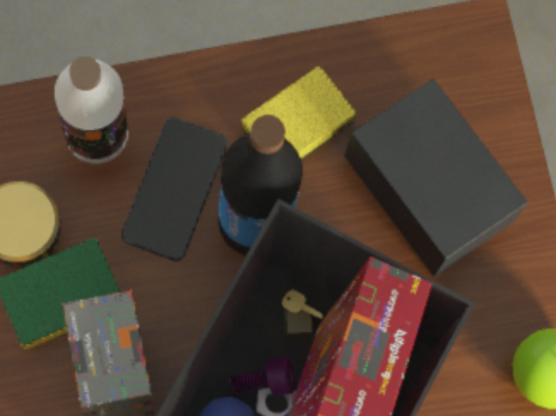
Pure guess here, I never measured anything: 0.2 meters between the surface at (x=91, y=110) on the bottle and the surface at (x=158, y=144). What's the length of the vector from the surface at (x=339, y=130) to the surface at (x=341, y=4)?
In the real scene, the surface at (x=339, y=130) and the surface at (x=341, y=4) are separated by 1.06 meters, point to point.
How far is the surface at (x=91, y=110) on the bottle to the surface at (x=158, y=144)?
Measured in 3D, the distance from the surface at (x=91, y=110) on the bottle to the surface at (x=158, y=144) is 0.15 meters.
